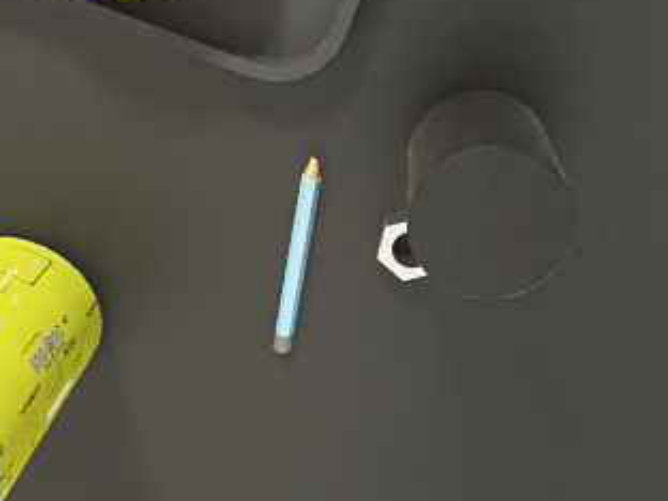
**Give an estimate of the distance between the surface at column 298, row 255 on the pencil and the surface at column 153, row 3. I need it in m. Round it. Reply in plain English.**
Close to 0.11 m.

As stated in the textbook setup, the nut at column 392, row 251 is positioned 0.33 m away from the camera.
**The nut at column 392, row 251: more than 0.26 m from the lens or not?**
yes

